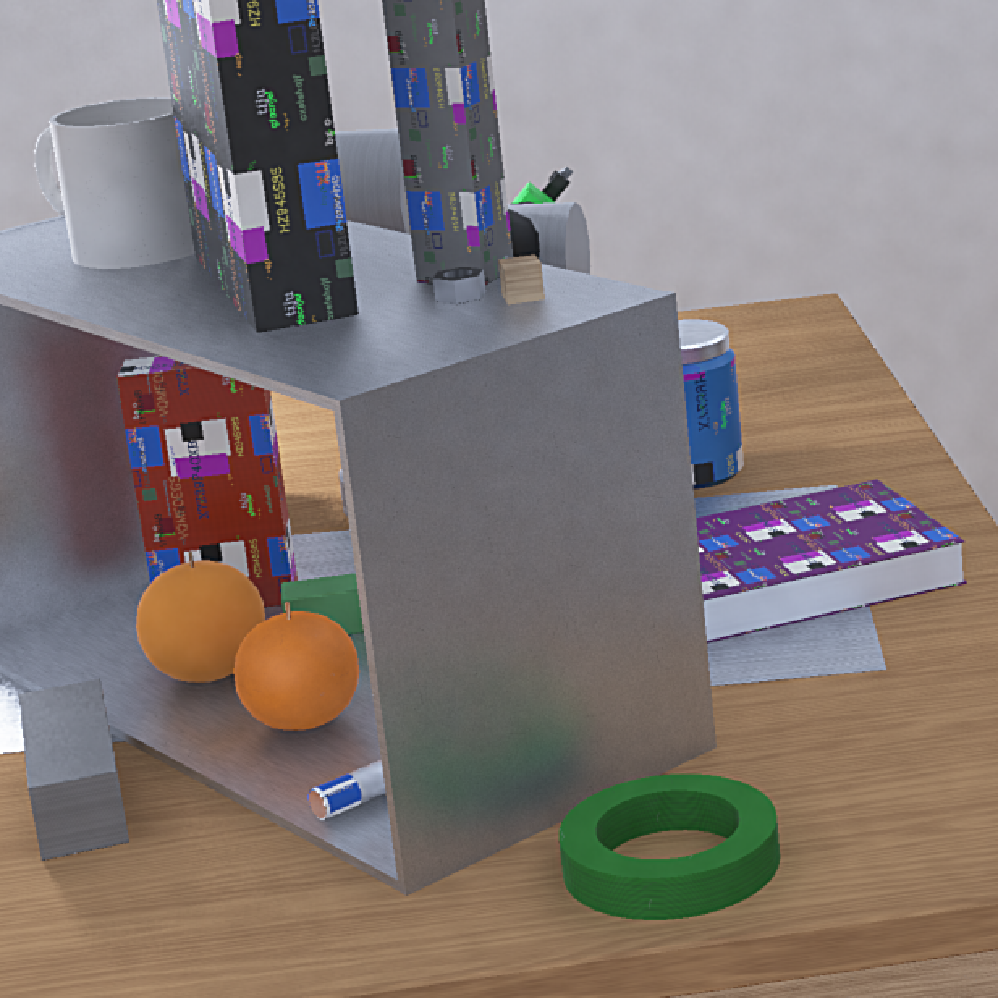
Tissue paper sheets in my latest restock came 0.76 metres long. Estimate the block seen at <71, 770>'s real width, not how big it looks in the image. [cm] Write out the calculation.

Depth ≈ 139.2 cm
Opposite edges: (27, 777), (113, 761)
Apparent size = sqrt((113 - 27)^2 + (777 - 761)^2) = 87 px
Focal length ≈ 2520 px
Real size = depth * apparent size / focal length = 139.2 * 87 / 2520 = 4.8 cm
